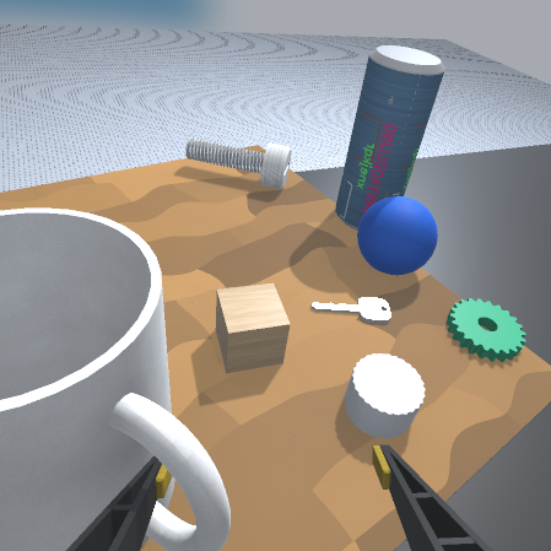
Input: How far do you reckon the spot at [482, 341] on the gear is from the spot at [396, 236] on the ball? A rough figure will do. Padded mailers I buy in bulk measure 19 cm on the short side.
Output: approx. 9 cm
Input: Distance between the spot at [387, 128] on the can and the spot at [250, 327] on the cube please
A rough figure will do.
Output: approx. 18 cm
